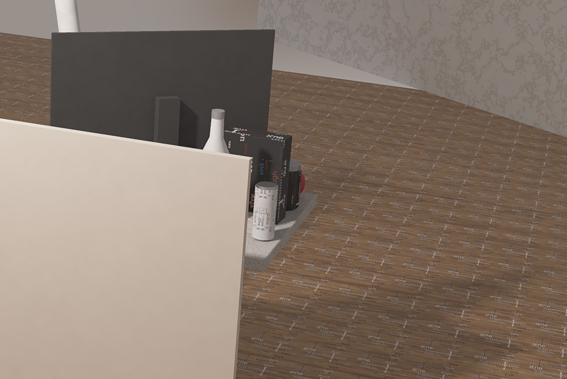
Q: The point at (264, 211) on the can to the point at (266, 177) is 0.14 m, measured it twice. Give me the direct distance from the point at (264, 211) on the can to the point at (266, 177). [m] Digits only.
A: 0.14
